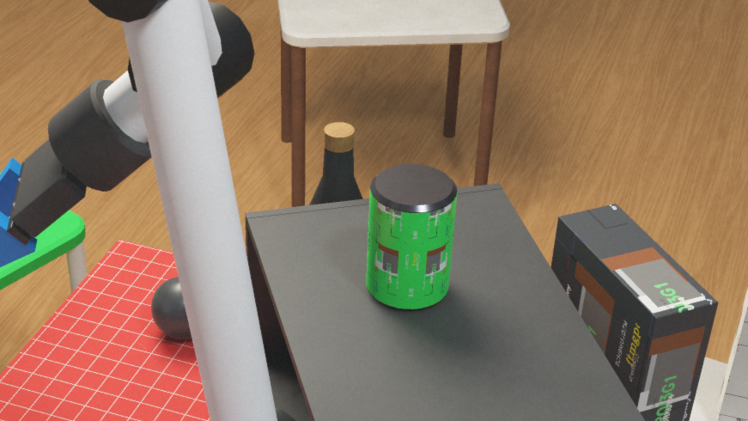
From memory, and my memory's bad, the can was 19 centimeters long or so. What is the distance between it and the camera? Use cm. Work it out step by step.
Real size ≈ 12.6 cm
Edges: (403, 309), (415, 164)
Size in pixels = √((415 - 403)² + (309 - 164)²) = 145 px
Focal length ≈ 1360 px
Distance from the camera = focal length · real size / size in pixels = 1360 · 12.6 / 145 = 118.2 cm
